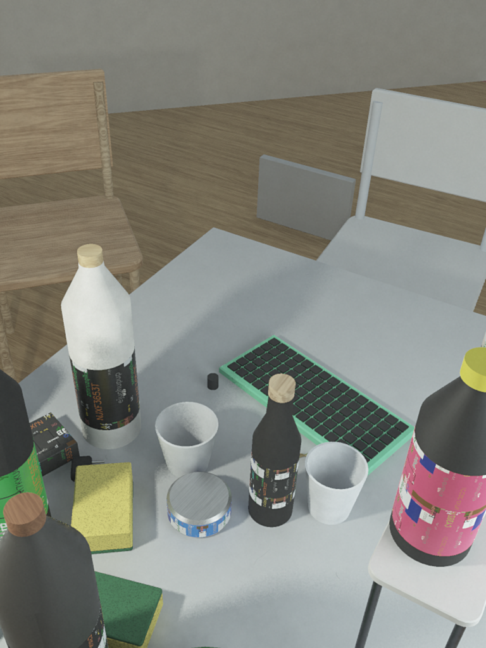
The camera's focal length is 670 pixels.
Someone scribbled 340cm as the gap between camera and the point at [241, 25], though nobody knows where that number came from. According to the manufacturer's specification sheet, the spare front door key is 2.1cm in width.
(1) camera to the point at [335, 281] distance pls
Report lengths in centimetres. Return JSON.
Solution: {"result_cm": 133.6}
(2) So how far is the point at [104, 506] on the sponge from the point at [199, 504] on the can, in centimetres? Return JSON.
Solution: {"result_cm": 11.9}
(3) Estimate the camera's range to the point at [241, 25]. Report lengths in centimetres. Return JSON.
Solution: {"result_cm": 382.9}
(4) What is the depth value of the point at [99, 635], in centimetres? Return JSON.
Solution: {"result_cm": 62.6}
